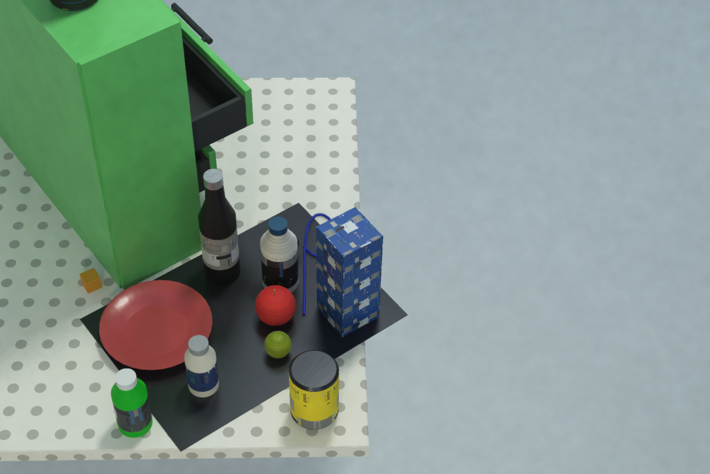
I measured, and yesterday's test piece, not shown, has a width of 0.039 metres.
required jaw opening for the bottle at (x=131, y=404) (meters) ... 0.05
